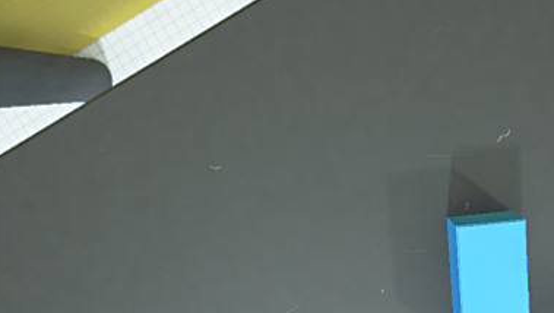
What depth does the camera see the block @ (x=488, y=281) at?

It's about 25.1 cm away.

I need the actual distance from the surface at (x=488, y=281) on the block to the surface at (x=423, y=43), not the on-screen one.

My estimate is 11.7 cm.

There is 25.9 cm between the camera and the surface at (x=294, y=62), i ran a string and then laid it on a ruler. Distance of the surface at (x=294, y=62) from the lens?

The stated value is 25.9 cm.

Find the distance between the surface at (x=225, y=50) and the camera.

Depth: 26 cm.

